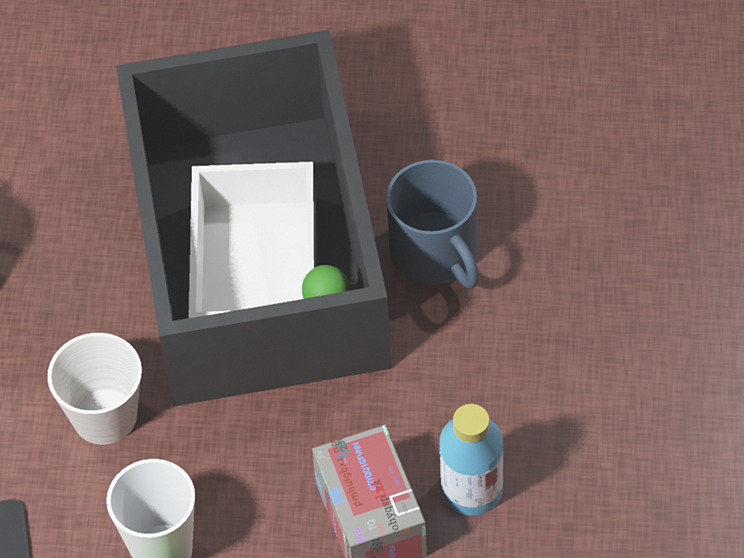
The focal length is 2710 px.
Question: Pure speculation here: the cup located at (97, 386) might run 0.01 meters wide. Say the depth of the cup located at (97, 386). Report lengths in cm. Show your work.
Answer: Real size ≈ 8.2 cm
Endpoints: (48, 383), (138, 392)
Size in pixels = √((138 − 48)² + (392 − 383)²) = 90 px
Depth = focal length × real size / size in pixels = 2710 × 8.2 / 90 = 246.9 cm
